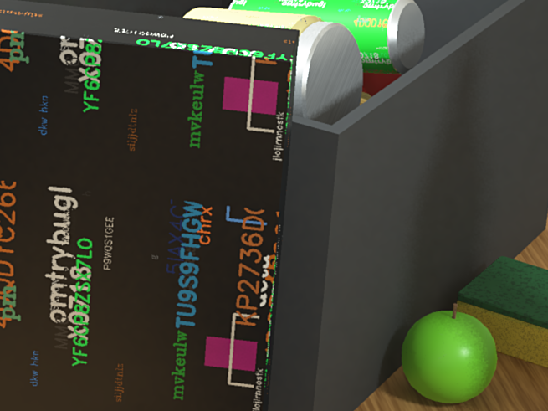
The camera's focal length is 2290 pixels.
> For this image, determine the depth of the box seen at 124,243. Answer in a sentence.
The box seen at 124,243 sits about 4.4 feet away.
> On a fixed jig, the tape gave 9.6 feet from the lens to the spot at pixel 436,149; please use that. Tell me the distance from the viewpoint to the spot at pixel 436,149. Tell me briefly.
9.6 feet.
